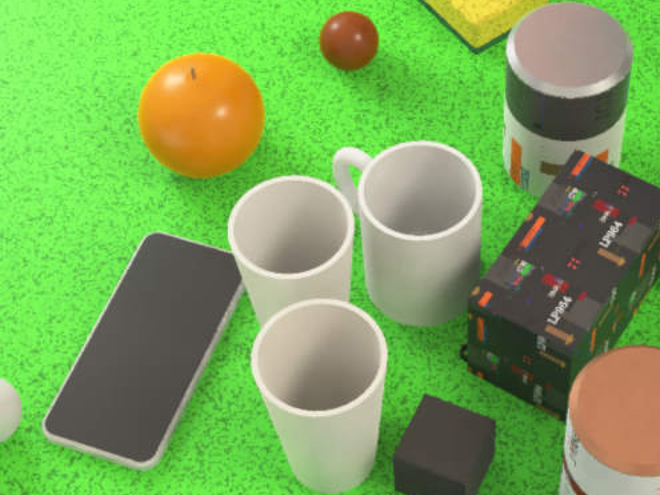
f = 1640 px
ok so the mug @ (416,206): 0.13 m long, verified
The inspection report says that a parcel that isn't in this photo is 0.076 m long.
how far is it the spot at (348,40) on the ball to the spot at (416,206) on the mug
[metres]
around 0.161 m
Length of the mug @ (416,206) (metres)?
0.13 m
